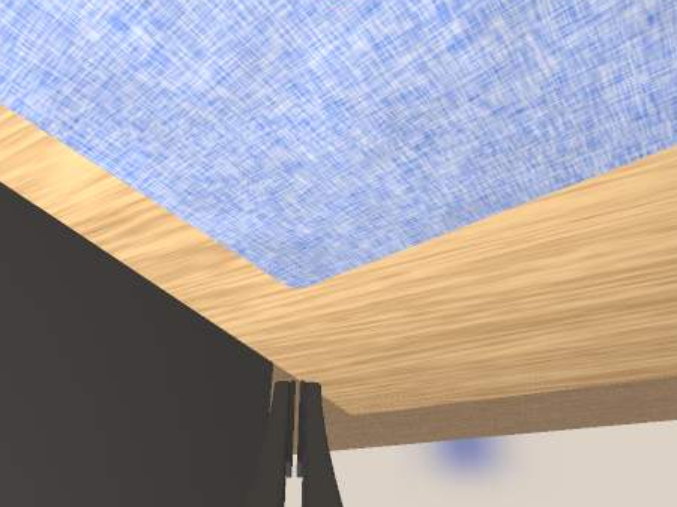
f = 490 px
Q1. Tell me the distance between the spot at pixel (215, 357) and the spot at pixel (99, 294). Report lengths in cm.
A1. 26

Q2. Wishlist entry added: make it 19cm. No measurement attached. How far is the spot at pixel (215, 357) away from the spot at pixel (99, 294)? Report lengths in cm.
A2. 26

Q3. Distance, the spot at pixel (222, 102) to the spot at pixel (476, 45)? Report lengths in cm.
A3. 15.9

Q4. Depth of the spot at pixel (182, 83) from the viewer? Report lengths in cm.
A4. 30.6

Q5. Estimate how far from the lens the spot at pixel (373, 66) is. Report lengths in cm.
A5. 29.8

